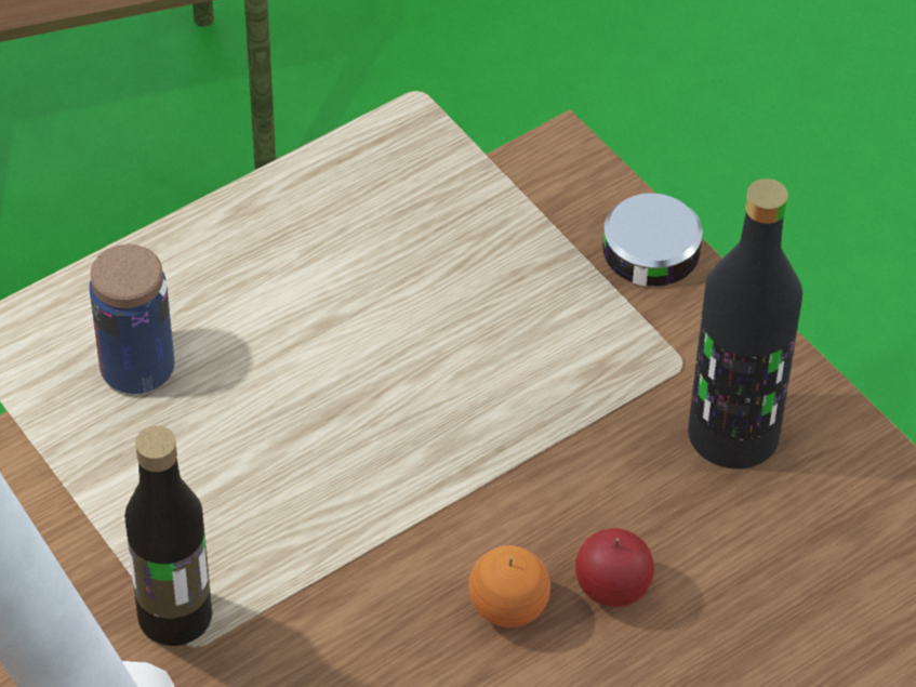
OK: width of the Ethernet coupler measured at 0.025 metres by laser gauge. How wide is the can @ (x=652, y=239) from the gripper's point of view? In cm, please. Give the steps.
Depth: about 248.5 cm
Endpoints: (604, 236), (700, 243)
Span in pixels = sqrt((700 - 604)^2 + (243 - 236)^2) = 96 px
Focal length: about 2870 px
True span = depth * span in pixels / focal length = 248.5 * 96 / 2870 = 8.3 cm
